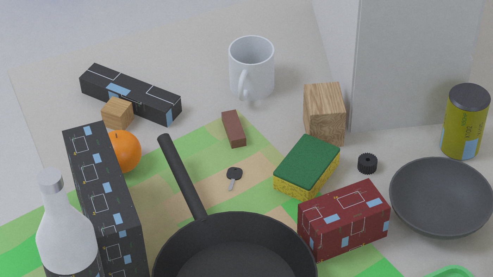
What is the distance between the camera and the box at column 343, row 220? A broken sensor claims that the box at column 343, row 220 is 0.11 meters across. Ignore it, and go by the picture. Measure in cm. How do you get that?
Physical span ≈ 9.5 cm
Edges: (332, 191), (355, 248)
Span in the image = sqrt((355 - 332)^2 + (248 - 191)^2) = 61 px
Focal length ≈ 900 px
Depth = focal length * physical span / span in the image = 900 * 9.5 / 61 = 140.2 cm
